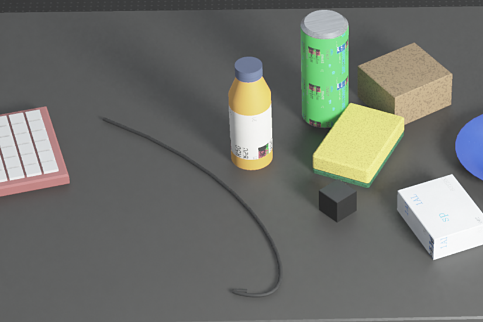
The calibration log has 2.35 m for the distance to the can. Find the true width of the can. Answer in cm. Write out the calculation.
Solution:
Depth ~ 235.0 cm (your figure)
Endpoints: (301, 69), (348, 69)
Size in the image = 348 - 301 = 47 px
Focal length ~ 2100 px
Real size = depth * size in the image / focal length = 235.0 * 47 / 2100 = 5.3 cm
